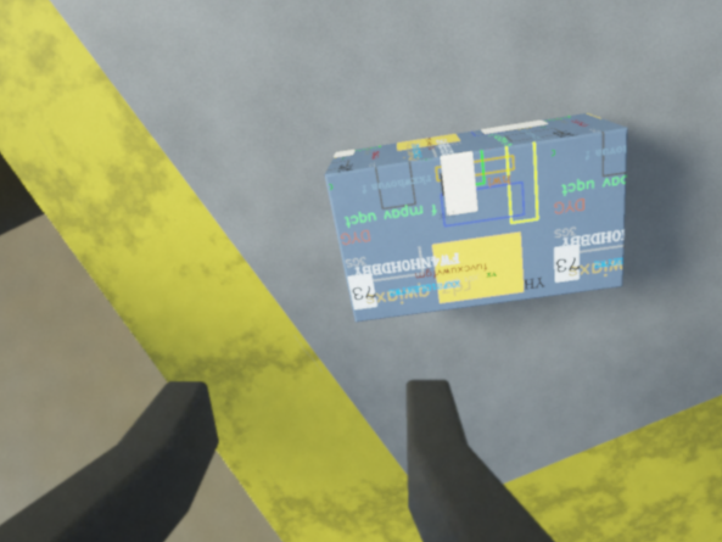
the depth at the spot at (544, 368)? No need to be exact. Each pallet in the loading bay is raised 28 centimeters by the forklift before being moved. 26 centimeters
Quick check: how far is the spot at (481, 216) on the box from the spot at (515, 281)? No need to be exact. 3 centimeters
